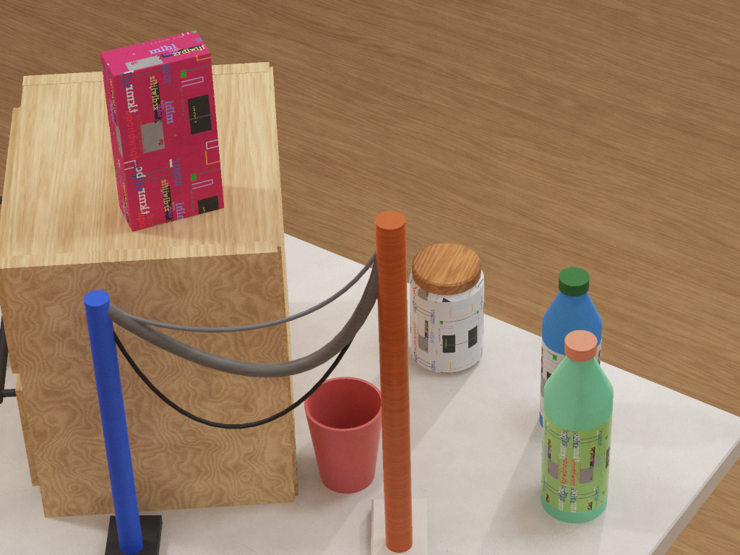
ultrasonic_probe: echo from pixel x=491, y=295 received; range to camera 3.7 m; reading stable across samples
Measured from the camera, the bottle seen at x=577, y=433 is 2.26 m away.
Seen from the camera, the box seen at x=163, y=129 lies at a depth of 2.13 m.
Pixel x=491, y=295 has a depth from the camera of 3.7 m.
